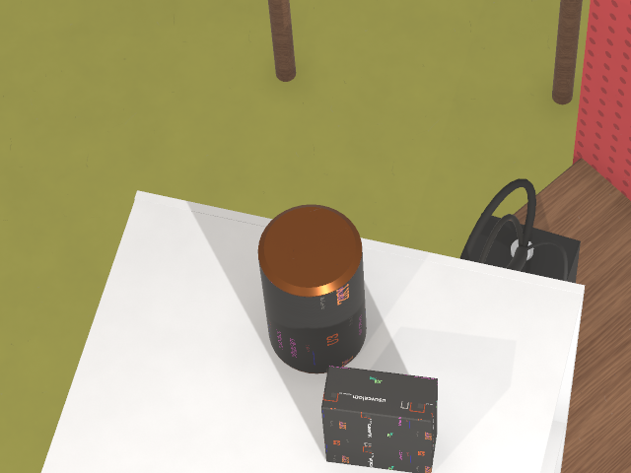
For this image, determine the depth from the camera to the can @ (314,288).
approximately 1.45 metres

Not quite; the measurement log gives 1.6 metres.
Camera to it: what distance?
1.6 metres

